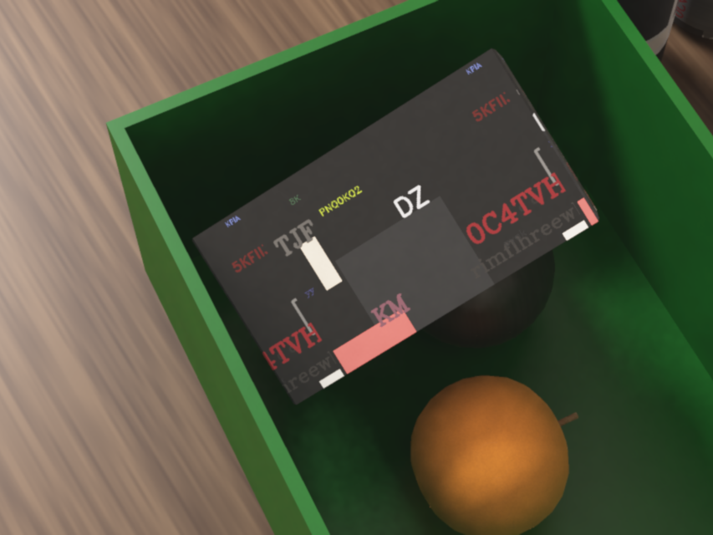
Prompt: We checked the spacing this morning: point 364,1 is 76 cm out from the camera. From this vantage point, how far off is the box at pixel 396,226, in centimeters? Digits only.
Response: 55.7

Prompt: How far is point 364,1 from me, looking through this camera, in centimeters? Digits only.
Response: 76

